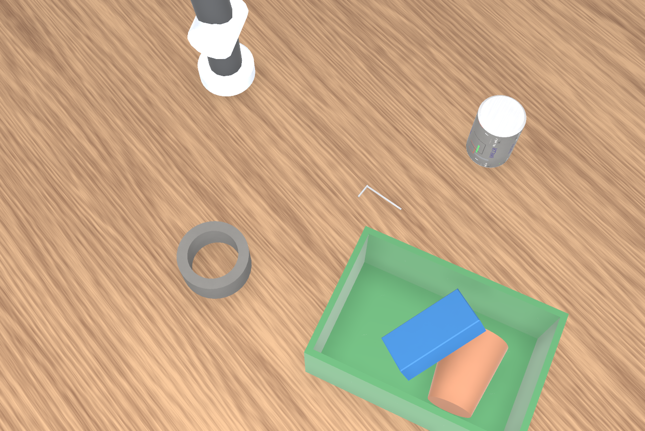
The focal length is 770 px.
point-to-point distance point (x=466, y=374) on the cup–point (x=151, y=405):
17.7 inches.
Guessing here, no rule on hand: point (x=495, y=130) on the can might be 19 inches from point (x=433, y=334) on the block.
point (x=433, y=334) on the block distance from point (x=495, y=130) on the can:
13.1 inches.
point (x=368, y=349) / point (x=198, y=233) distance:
12.1 inches.
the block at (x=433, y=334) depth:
40.6 inches.
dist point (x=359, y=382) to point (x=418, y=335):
4.1 inches.
